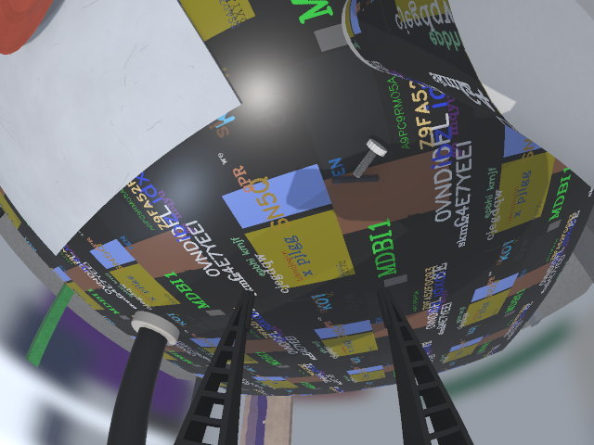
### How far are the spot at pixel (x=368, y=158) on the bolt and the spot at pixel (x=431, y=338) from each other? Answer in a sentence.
A straight line from the spot at pixel (x=368, y=158) on the bolt to the spot at pixel (x=431, y=338) would be 15.1 inches long.

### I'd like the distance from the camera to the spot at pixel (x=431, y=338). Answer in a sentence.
Measured from the camera, the spot at pixel (x=431, y=338) is 14.4 inches away.

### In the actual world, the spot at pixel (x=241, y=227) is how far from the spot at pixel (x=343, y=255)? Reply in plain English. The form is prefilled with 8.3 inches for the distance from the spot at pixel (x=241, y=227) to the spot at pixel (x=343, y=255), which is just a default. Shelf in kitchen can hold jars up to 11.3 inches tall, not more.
Straight-line distance, the spot at pixel (x=241, y=227) to the spot at pixel (x=343, y=255): 3.8 inches.

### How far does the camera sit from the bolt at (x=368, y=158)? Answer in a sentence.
The bolt at (x=368, y=158) has a depth from the camera of 6.1 inches.

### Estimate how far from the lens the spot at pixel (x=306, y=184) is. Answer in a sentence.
The spot at pixel (x=306, y=184) sits 7.2 inches from the camera.

